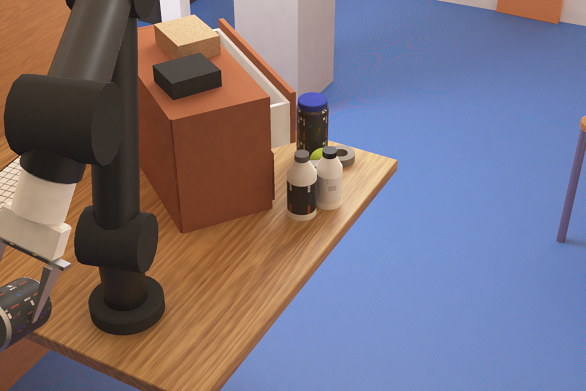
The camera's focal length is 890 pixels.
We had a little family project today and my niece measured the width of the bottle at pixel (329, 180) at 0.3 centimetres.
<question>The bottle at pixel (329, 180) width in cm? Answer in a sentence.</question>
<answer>Roughly 5 centimetres. The 0.3 centimetres figure must have the wrong number or unit.</answer>
